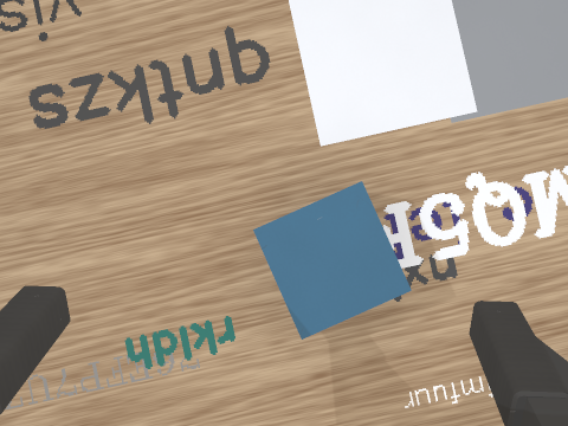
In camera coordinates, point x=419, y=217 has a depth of 0.21 m.
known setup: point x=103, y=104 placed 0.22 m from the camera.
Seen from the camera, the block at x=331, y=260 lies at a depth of 0.17 m.
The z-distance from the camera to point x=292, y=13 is 0.22 m.
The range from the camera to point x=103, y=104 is 0.22 m.
